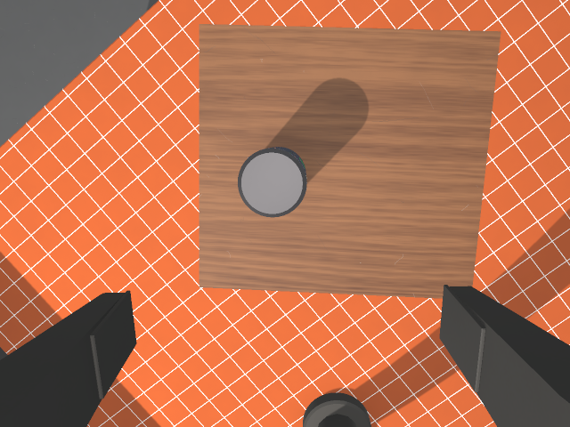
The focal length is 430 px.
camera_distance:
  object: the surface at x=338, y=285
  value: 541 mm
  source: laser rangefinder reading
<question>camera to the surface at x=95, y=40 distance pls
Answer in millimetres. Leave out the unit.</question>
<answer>1166</answer>
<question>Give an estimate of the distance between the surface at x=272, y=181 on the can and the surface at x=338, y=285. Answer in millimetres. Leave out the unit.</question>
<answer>202</answer>
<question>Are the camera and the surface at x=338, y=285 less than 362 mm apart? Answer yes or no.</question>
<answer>no</answer>
